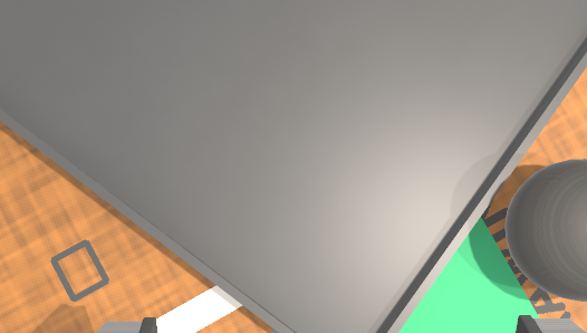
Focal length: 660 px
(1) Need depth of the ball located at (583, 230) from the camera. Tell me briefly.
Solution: Somewhere near 28.2cm.
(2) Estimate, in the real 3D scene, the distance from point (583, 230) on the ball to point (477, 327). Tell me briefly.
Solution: roughly 8.4cm
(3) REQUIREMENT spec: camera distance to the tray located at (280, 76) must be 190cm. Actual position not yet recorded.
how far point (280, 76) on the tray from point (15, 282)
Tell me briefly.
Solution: Around 17.1cm, point to point.
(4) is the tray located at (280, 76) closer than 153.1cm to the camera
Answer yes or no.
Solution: Yes
